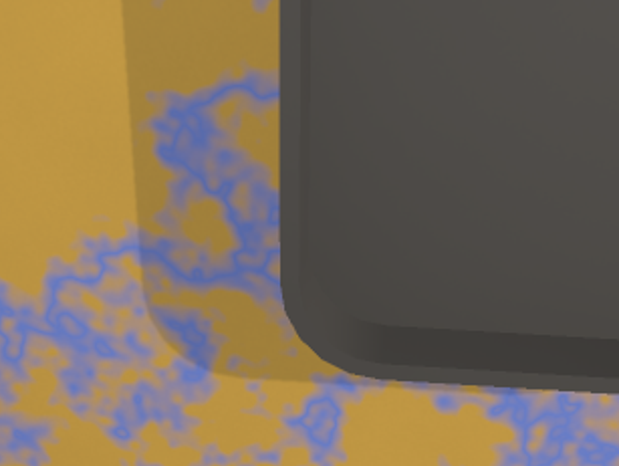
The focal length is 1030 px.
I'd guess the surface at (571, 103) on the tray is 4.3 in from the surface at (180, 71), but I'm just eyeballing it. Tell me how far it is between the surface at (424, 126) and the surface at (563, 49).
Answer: ~1 in.
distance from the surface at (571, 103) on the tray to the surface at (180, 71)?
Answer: ~2.5 in.
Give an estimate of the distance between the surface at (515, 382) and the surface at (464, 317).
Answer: ~0.7 in.
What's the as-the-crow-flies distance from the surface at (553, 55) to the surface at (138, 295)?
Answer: ~3.3 in.
